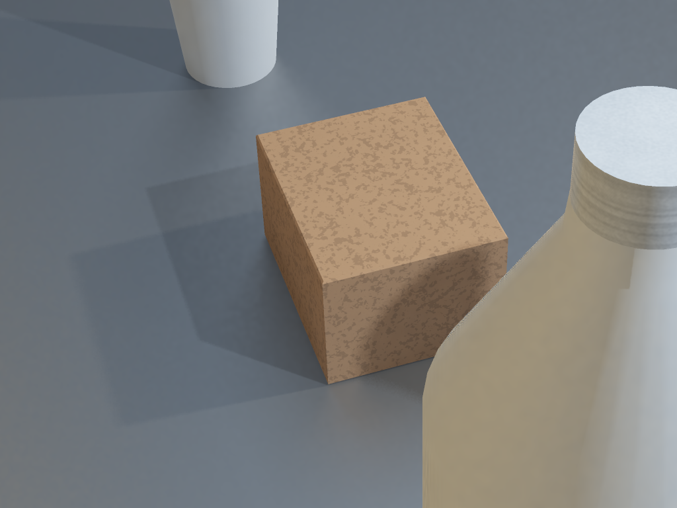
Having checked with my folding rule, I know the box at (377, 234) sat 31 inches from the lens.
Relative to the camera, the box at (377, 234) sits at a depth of 31 inches.
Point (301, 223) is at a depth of 31 inches.
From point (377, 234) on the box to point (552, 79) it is 10 inches.
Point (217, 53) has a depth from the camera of 38 inches.
